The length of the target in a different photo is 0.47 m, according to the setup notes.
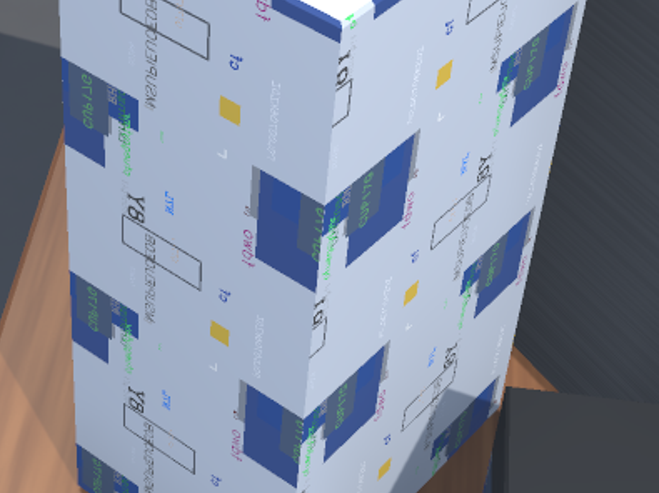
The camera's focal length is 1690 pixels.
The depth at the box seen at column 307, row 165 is 0.294 m.
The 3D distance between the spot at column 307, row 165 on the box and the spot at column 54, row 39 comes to 1.561 m.
